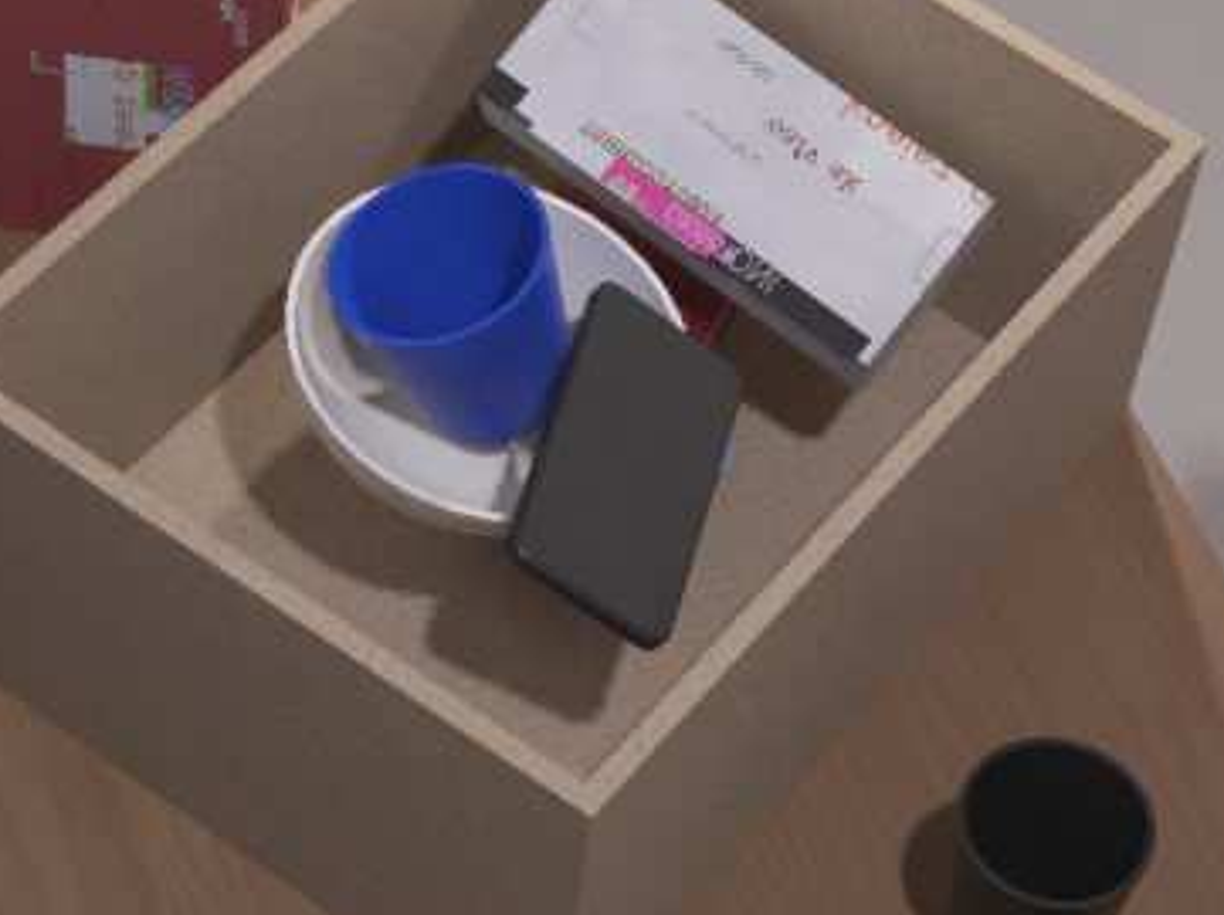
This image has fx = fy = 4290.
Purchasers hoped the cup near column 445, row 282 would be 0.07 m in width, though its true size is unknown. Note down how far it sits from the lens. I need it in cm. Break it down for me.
Physical span ≈ 9.8 cm
Opposite edges: (383, 192), (554, 388)
Span in the image = √((554 - 383)² + (388 - 192)²) = 260 px
Depth = focal length × physical span / span in the image = 4290 × 9.8 / 260 = 161.7 cm
